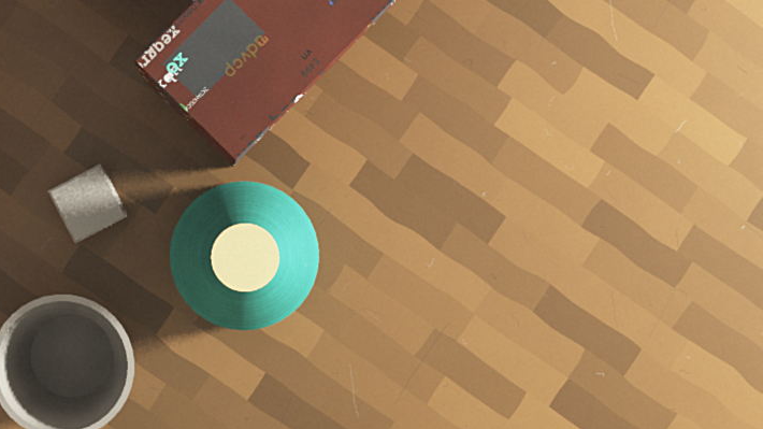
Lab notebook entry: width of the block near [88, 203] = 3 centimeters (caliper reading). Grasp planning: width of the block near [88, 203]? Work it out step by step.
True size ≈ 3.0 cm (given)
There's nothing to calculate: the width is 3.0 cm.
